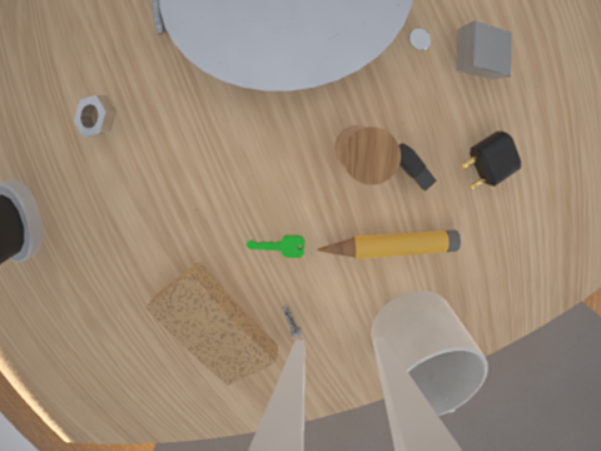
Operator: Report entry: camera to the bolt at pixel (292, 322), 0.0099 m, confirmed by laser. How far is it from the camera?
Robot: Roughly 0.276 m. The 0.0099 m figure must have the wrong number or unit.
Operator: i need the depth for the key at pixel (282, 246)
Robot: Around 0.257 m
